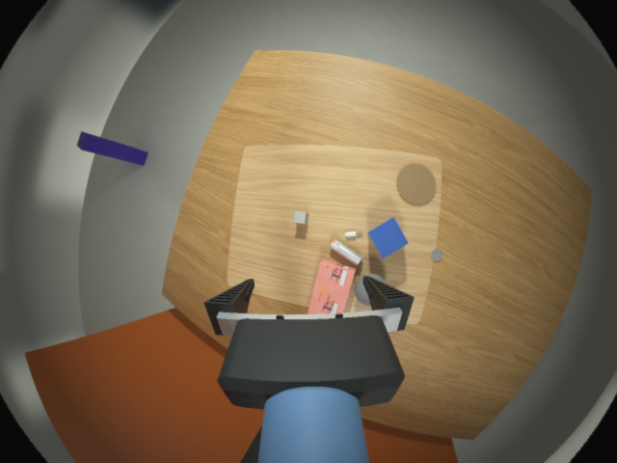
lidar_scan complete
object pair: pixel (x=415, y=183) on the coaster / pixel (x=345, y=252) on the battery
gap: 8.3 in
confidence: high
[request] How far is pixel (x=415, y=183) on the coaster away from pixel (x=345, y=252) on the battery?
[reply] According to the information above, 8.3 in.
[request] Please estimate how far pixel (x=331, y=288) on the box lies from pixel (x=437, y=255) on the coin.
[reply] Straight line: 9.4 in.
